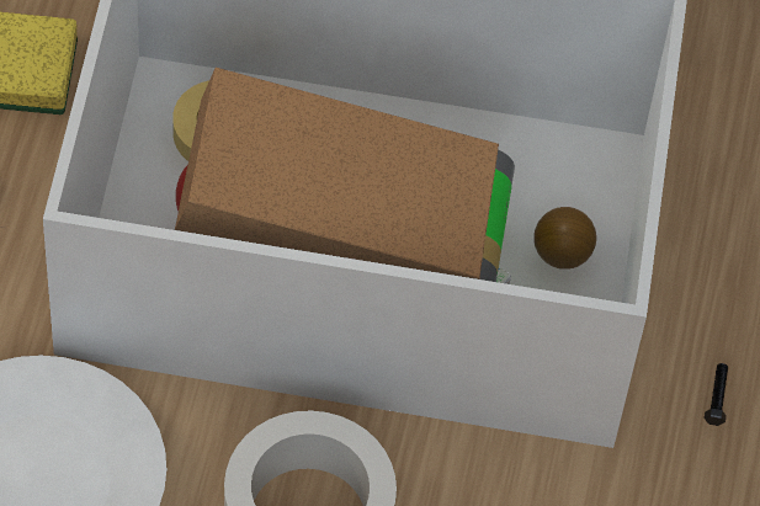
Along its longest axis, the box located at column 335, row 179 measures 0.2 meters.
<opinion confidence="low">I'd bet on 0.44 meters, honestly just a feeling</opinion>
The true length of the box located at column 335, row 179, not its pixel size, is 0.2 meters.
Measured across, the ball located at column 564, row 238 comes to 0.04 meters.
